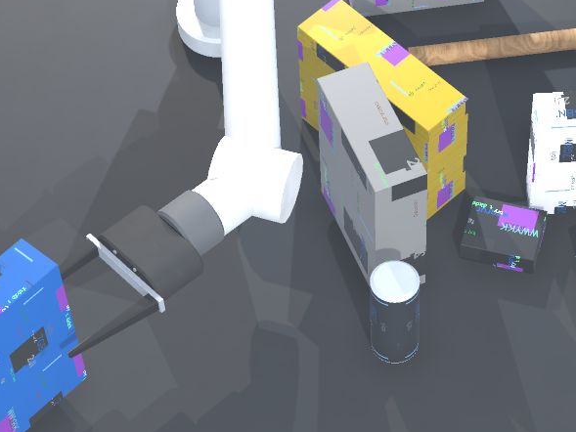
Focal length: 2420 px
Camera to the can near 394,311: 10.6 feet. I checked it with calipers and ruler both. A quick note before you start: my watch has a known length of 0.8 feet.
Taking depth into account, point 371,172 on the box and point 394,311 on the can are 0.6 feet apart.
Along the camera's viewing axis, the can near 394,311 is 10.6 feet out.
